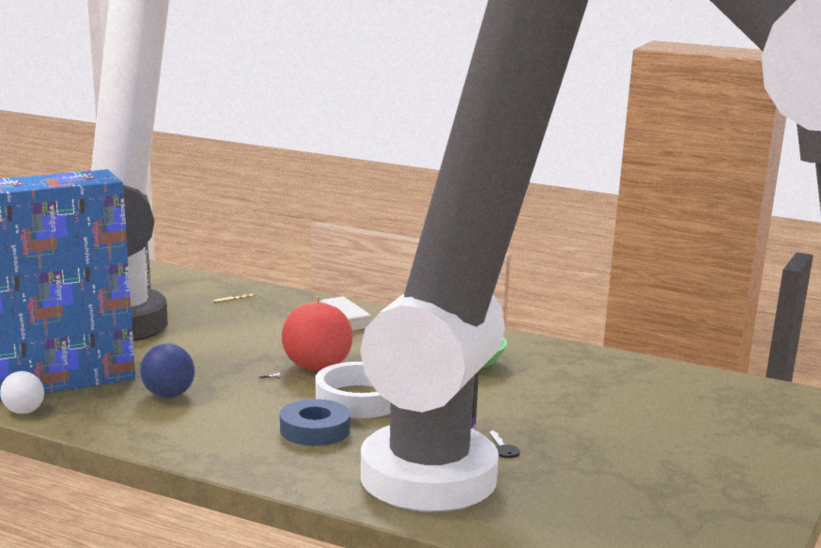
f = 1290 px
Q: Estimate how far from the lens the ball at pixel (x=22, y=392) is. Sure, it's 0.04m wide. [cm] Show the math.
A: Actual size = 4.0 cm (as stated)
Endpoints: (0, 392), (43, 392)
Size in the image = 43 − 0 = 43 px
Distance from the camera = focal length × actual size / size in the image = 1290 × 4.0 / 43 = 120.0 cm
